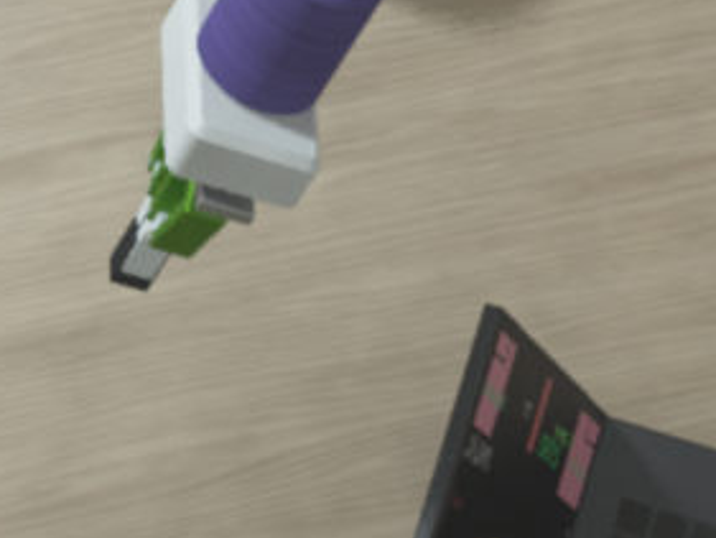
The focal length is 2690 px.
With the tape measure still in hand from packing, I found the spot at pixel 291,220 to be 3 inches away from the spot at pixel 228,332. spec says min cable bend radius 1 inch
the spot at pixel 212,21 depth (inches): 46
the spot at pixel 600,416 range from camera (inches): 60
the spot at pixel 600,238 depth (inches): 62
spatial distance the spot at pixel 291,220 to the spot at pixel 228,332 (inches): 3
